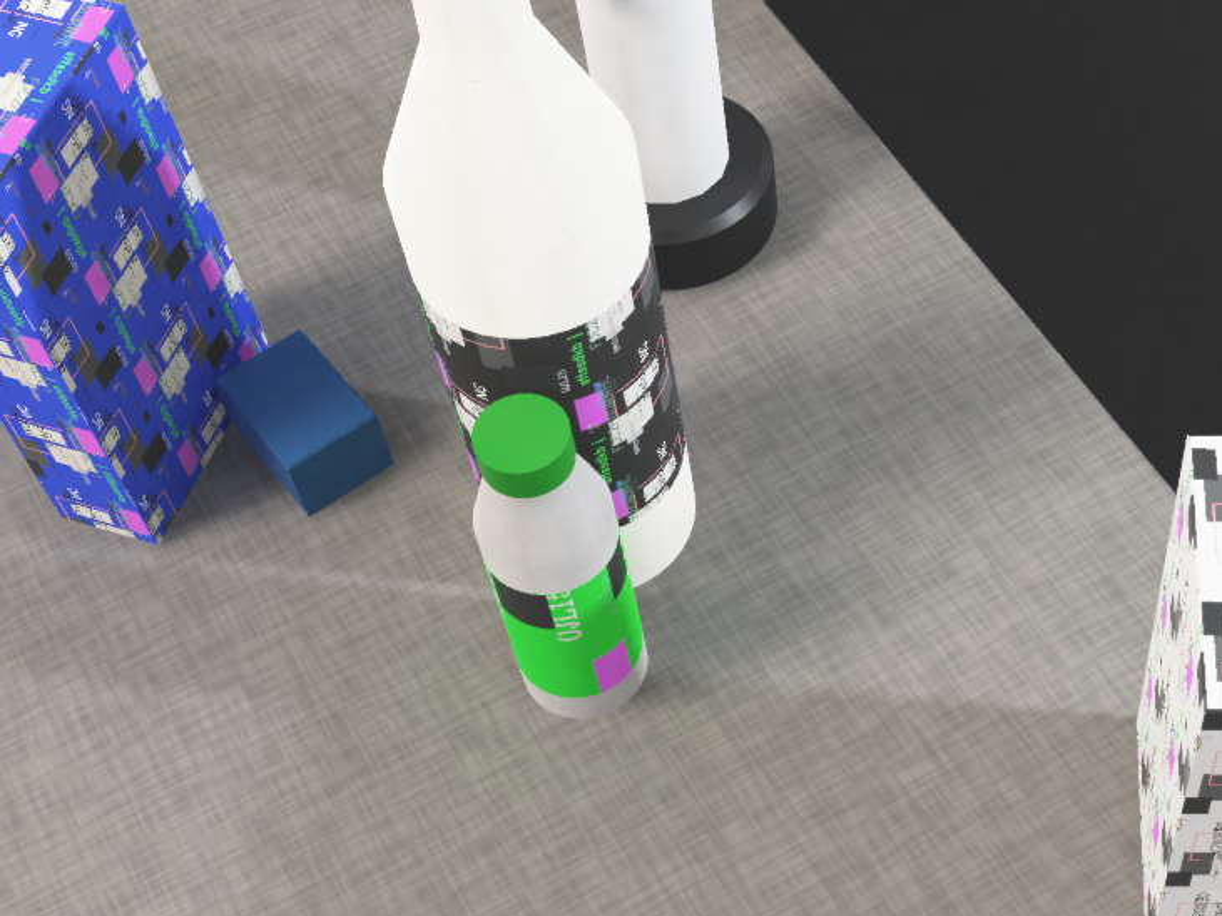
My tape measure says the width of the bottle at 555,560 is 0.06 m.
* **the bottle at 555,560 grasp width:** 0.06 m
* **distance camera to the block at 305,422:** 1.07 m
